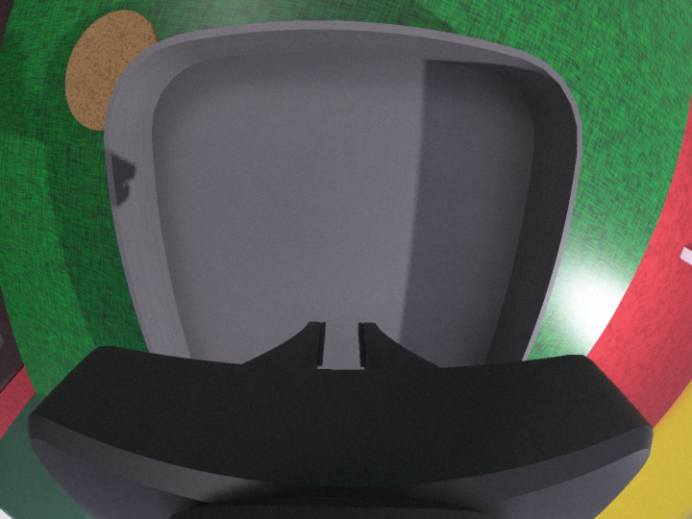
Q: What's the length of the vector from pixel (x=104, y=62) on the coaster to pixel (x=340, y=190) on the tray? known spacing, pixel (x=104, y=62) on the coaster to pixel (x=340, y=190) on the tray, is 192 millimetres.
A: 192 millimetres
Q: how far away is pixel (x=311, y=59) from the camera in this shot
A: 158 millimetres
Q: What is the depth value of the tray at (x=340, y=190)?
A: 191 millimetres
